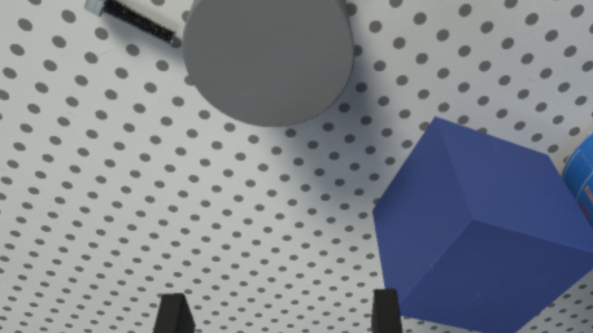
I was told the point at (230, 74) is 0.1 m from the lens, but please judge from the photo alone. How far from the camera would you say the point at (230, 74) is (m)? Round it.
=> 0.13
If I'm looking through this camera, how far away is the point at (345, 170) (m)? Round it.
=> 0.22
